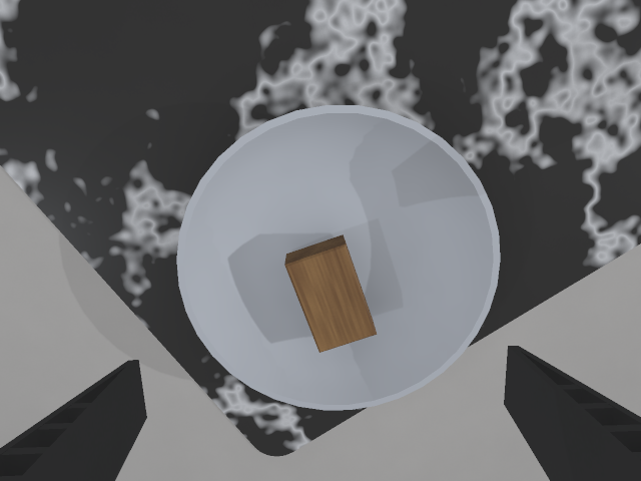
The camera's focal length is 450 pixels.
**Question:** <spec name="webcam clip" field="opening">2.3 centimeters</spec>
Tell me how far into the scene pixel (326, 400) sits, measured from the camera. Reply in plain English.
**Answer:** Close to 21.4 centimeters.

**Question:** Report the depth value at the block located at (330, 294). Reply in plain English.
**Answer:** About 20.1 centimeters from the camera.

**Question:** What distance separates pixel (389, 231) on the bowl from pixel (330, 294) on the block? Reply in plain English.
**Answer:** It's about 4.1 centimeters.

